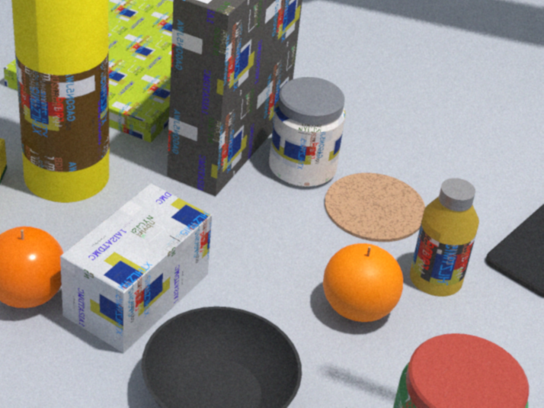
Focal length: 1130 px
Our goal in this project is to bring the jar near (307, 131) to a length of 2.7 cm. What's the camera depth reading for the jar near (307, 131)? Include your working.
True span ≈ 11.1 cm
Edge pixels: (301, 186), (313, 77)
Apparent span = √((313 - 301)² + (186 - 77)²) = 110 px
Distance from the camera = focal length · true span / apparent span = 1130 · 11.1 / 110 = 114.0 cm
